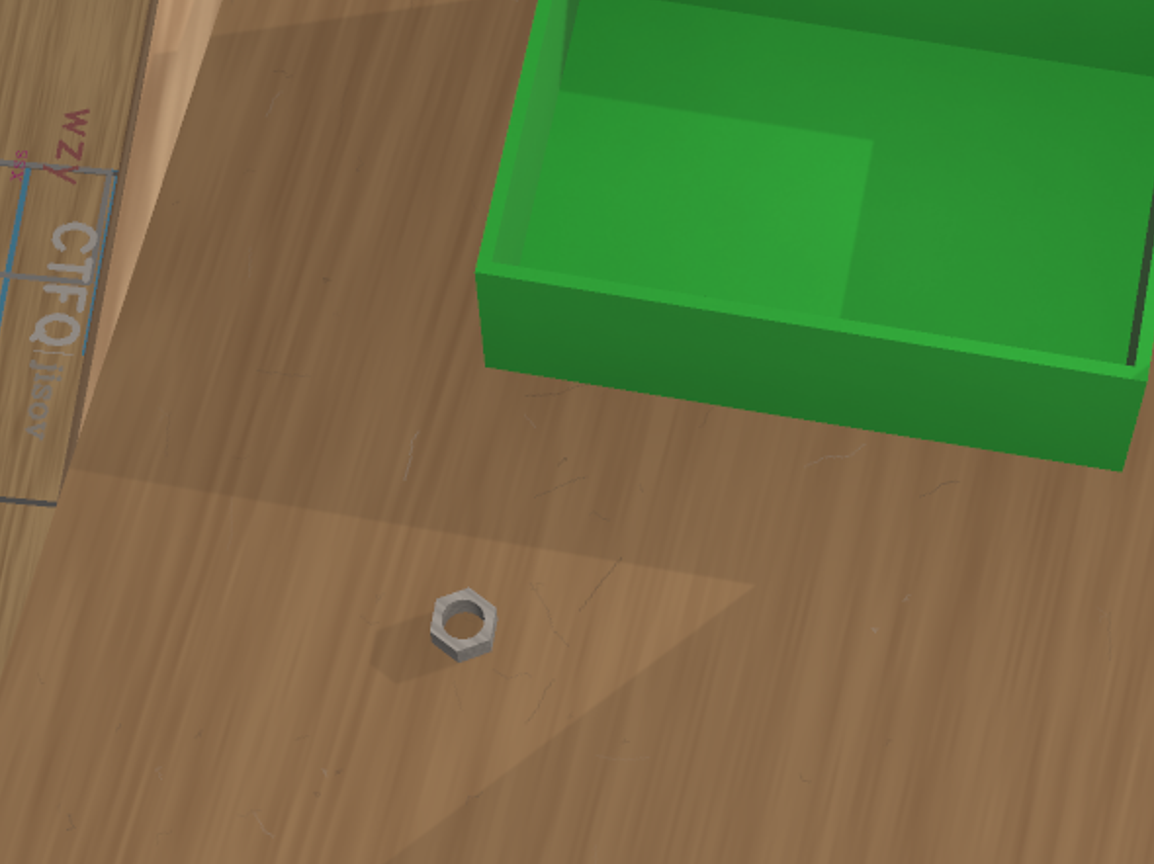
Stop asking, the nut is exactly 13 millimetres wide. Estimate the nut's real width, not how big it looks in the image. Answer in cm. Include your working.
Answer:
True size = 1.3 cm (from the question)
There's nothing to calculate: the width is 1.3 cm.
